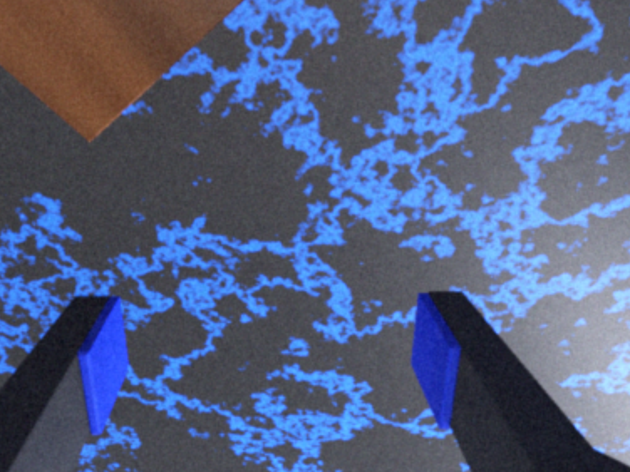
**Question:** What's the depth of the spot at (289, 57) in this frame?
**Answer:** Approximately 12.5 cm

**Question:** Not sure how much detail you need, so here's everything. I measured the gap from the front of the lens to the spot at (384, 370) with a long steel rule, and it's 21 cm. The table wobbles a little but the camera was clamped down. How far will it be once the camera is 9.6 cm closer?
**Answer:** 11.4 cm

